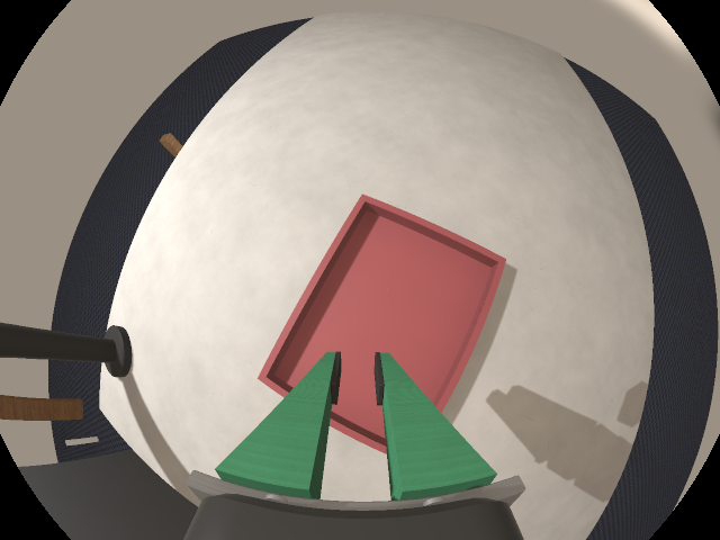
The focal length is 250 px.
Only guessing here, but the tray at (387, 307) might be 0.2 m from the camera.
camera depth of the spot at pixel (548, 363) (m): 0.21
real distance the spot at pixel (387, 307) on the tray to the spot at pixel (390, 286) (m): 0.02
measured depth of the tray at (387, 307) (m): 0.24
